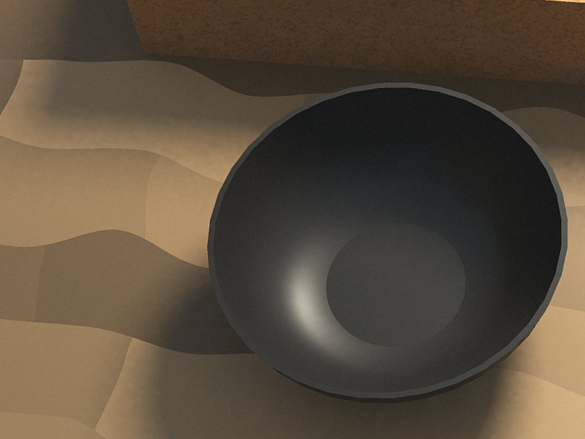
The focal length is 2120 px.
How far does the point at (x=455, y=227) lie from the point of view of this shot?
1.085 meters
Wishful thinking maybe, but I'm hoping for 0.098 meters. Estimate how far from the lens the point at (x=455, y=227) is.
1.085 meters
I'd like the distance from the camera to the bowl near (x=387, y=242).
1.088 meters
